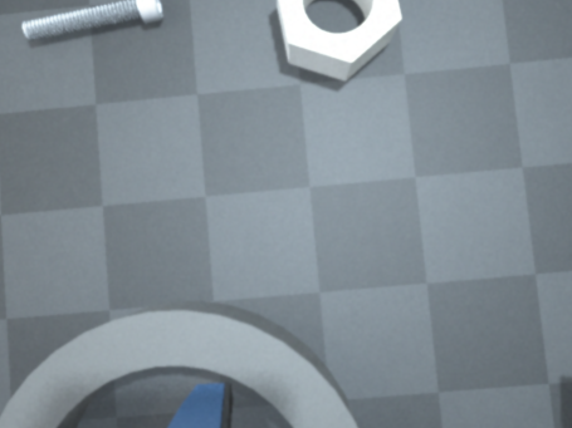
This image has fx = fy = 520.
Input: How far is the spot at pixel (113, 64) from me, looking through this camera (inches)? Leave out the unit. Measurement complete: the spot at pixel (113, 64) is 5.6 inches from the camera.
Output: 5.6
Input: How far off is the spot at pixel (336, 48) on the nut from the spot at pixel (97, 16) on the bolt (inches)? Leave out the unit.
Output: 2.5
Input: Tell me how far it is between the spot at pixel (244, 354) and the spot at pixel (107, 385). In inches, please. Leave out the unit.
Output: 1.8
